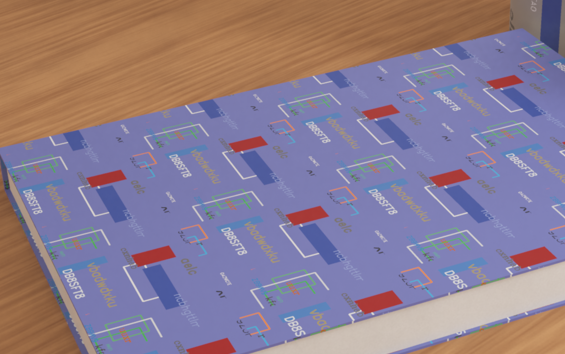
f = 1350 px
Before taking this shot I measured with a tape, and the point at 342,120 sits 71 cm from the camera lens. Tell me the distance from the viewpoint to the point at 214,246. Approximately 61.3 cm.
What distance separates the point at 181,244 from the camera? Approximately 61.6 cm.
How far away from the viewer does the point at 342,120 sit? 71 cm.
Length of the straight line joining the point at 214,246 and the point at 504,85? Approximately 21.1 cm.
